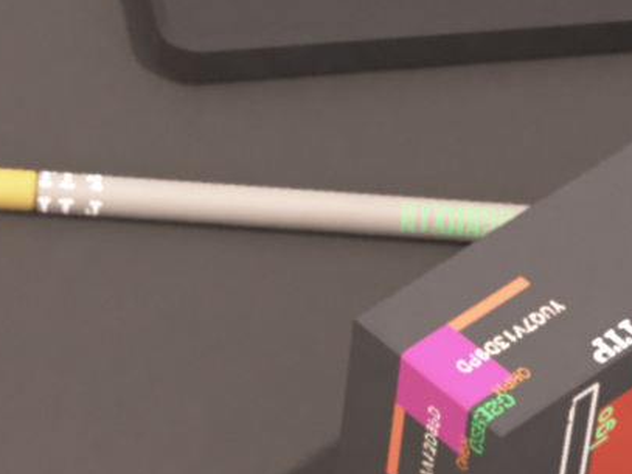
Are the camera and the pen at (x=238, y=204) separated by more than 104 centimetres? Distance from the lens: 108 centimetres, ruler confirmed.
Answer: yes
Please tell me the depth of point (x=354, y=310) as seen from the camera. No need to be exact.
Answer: approx. 107 centimetres
